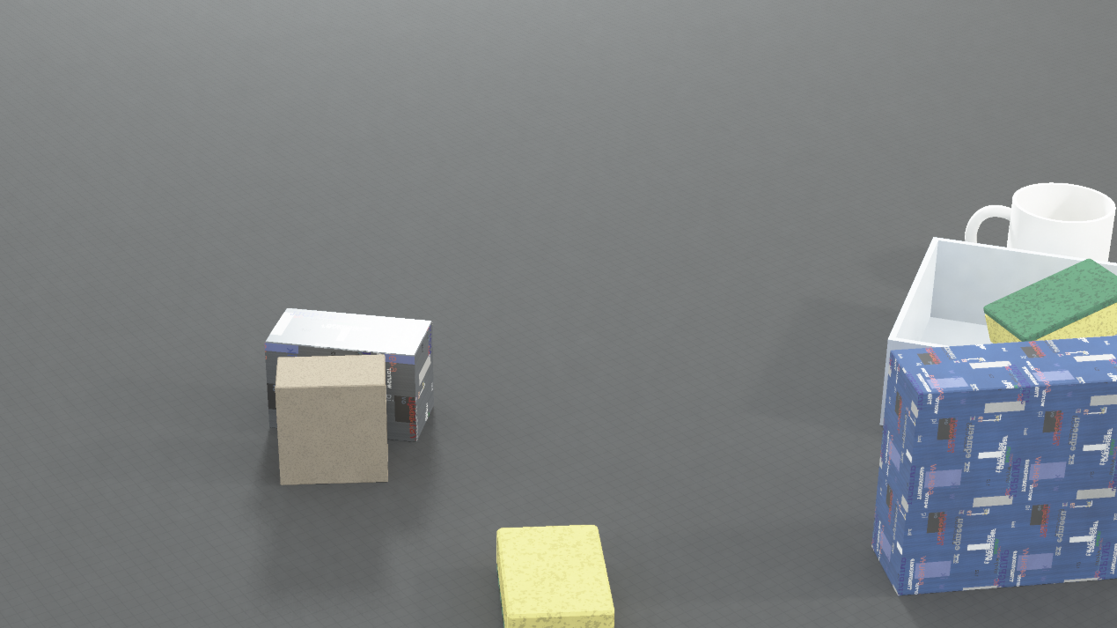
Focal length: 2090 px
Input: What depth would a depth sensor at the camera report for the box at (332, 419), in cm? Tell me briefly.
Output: Maybe 153 cm.
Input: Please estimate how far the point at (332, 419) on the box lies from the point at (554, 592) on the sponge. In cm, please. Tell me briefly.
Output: Somewhere around 25 cm.
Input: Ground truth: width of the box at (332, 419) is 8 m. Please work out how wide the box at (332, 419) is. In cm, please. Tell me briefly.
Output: Roughly 8 cm. The 8 m figure must have the wrong number or unit.
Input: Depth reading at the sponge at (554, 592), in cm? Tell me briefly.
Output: That's 137 cm.
